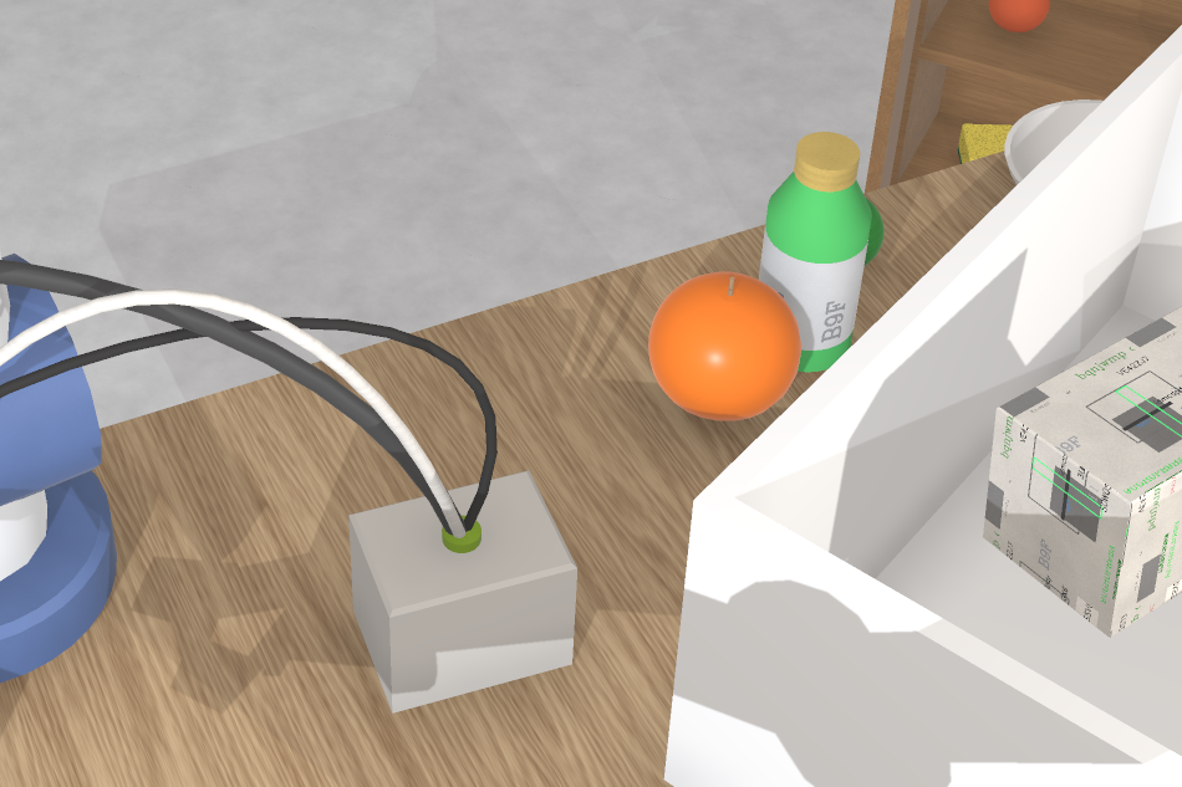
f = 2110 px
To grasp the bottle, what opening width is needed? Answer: 4.9 centimeters wide.
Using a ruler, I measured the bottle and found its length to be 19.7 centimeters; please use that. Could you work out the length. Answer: It's 19.7 centimeters long.
